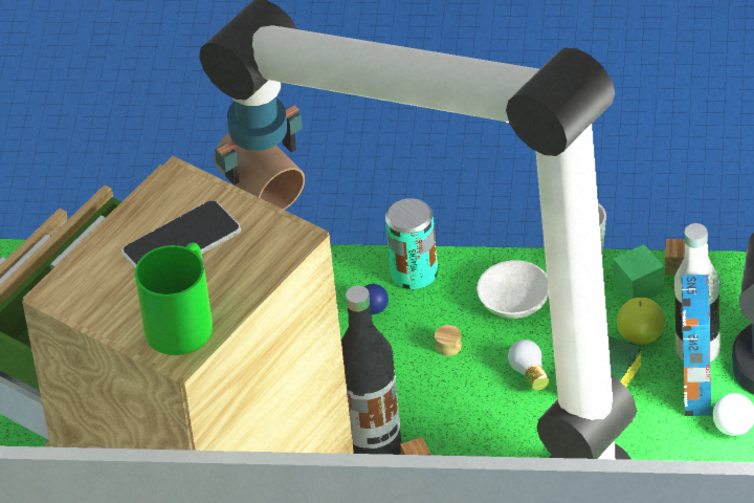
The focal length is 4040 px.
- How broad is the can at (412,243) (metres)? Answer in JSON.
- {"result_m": 0.07}
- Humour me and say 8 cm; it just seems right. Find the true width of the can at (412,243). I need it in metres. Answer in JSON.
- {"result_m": 0.07}
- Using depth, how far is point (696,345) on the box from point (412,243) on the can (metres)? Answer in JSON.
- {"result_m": 0.46}
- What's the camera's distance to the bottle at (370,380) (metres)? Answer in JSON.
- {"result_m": 5.28}
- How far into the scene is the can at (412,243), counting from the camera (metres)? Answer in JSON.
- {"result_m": 5.56}
